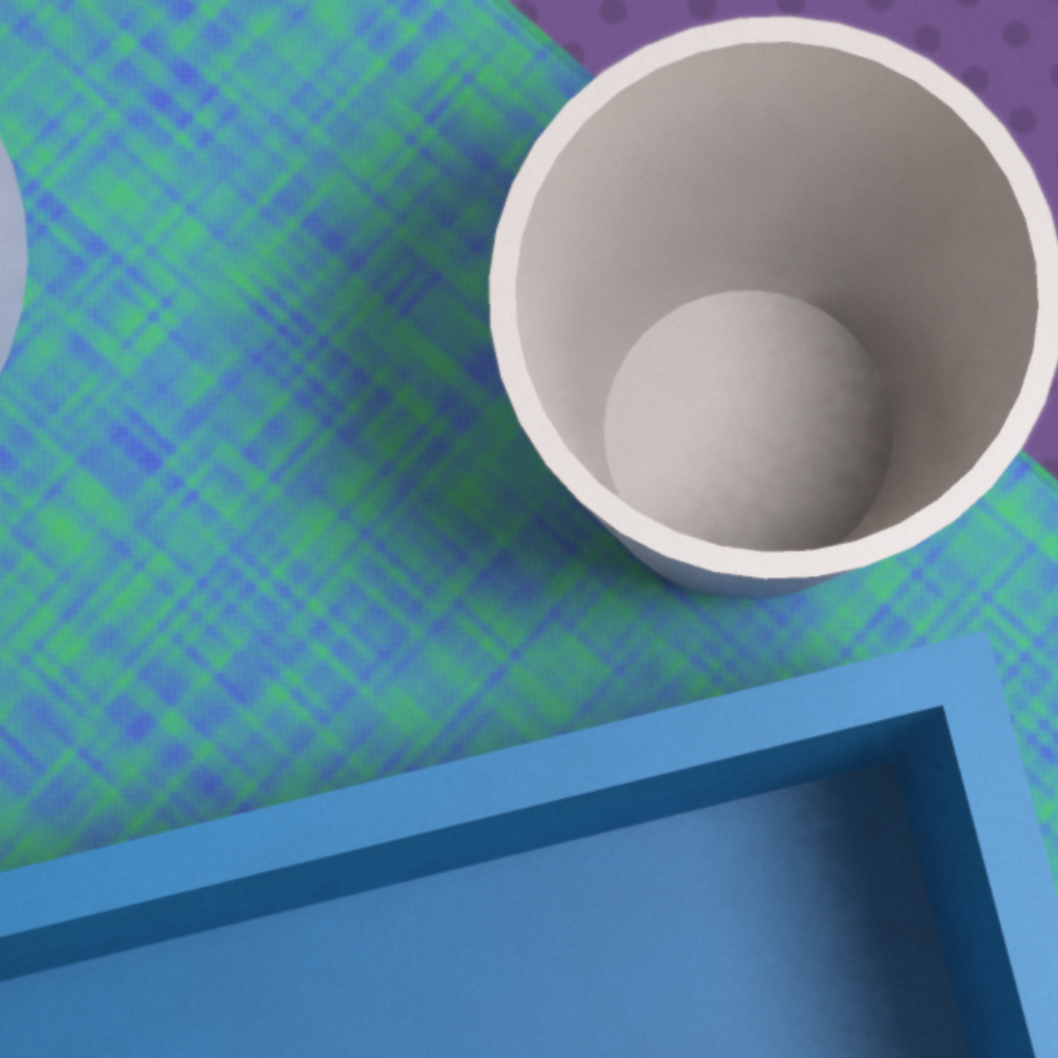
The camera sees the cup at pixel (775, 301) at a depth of 47 centimetres.
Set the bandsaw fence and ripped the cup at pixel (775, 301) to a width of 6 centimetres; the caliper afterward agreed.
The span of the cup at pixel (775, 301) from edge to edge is 6 centimetres.
